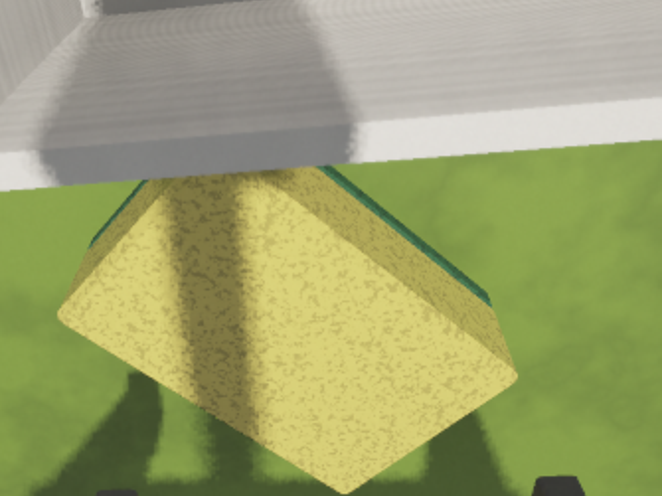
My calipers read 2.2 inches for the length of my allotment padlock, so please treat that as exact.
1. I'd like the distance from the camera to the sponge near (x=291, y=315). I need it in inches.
5.6
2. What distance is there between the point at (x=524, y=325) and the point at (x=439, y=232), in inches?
1.5
